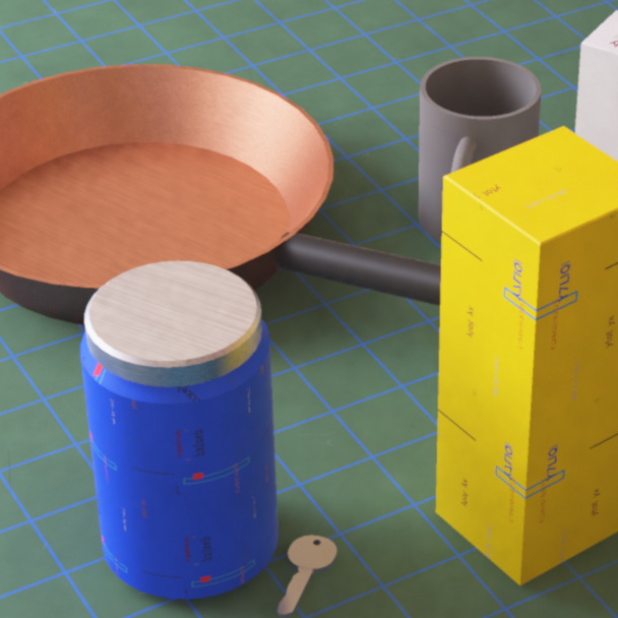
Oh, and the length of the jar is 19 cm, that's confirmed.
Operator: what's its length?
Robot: 19 cm
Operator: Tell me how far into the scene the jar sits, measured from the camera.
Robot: 110 cm
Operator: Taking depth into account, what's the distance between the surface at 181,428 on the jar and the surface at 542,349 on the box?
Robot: 19 cm
